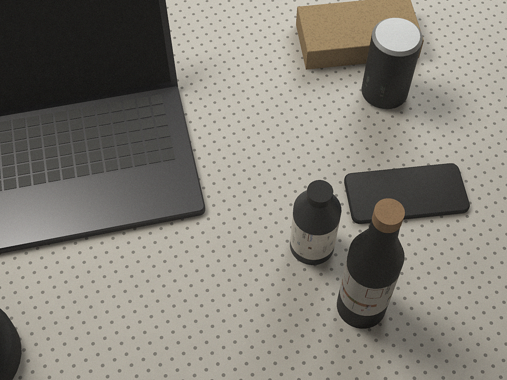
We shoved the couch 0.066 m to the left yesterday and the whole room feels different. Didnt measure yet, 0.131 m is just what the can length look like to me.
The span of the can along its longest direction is 0.132 m.
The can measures 0.064 m across.
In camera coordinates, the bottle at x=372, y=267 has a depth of 0.864 m.
